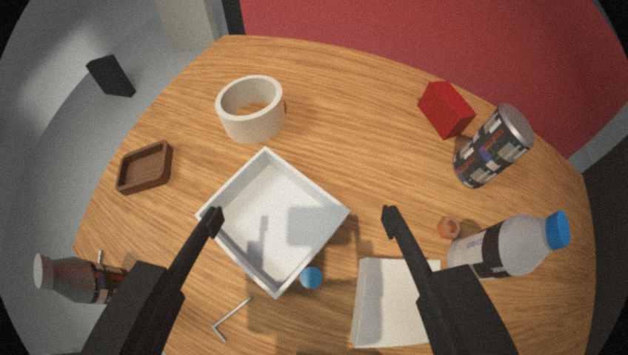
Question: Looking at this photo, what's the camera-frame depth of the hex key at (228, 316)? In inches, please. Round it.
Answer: I'd say 7 in.

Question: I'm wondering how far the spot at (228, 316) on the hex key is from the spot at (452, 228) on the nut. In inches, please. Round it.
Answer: Somewhere around 11 in.

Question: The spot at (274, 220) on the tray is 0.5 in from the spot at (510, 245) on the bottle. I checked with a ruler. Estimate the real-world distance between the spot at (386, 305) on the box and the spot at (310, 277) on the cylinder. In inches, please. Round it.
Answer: Estimated: 3 in.

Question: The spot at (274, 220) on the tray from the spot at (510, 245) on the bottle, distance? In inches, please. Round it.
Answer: Roughly 9 in. The 0.5 in figure must have the wrong number or unit.

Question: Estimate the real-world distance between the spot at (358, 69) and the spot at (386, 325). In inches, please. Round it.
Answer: It comes to 16 in.

